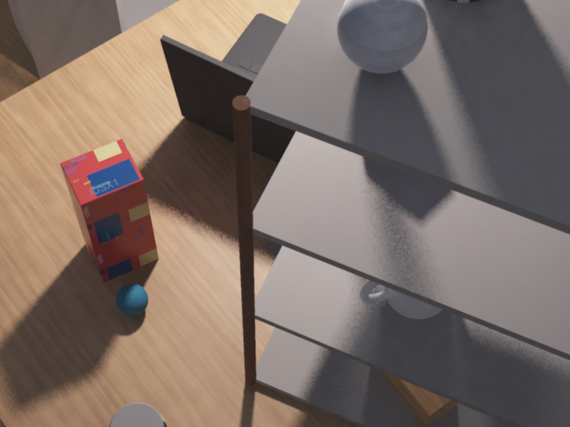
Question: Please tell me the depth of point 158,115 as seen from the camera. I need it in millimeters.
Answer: 1464

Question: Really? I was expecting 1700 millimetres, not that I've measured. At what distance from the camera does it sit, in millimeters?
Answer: 1464

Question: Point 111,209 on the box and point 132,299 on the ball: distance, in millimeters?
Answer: 136

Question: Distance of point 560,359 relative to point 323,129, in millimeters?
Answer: 455

